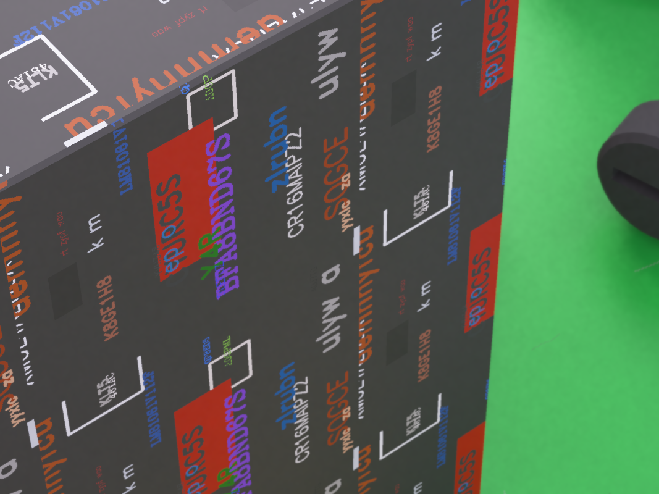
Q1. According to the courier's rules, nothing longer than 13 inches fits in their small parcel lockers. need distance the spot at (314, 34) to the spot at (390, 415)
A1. approximately 4.8 inches

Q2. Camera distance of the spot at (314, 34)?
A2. approximately 14.3 inches

